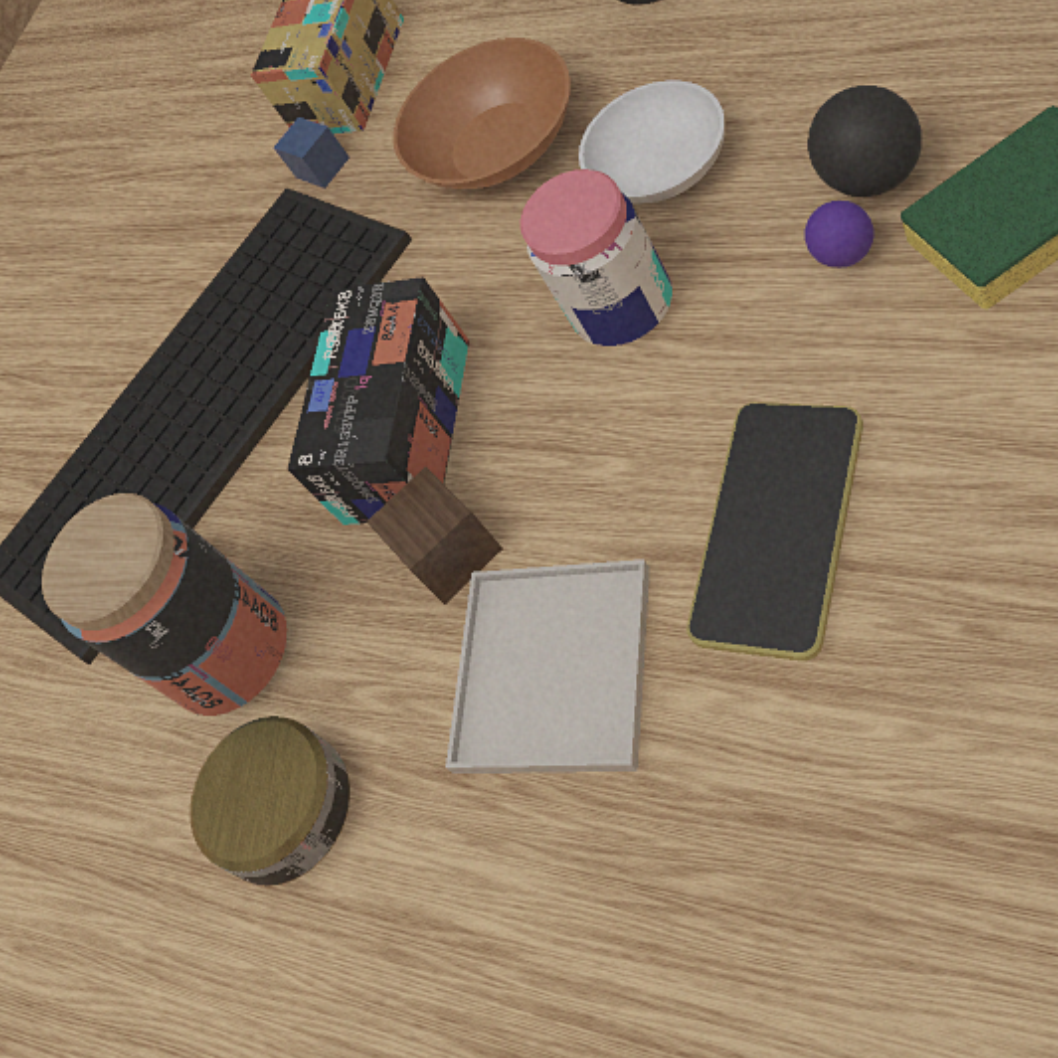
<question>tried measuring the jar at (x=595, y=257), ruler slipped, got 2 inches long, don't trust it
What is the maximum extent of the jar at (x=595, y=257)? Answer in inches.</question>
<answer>approx. 4.4 inches</answer>
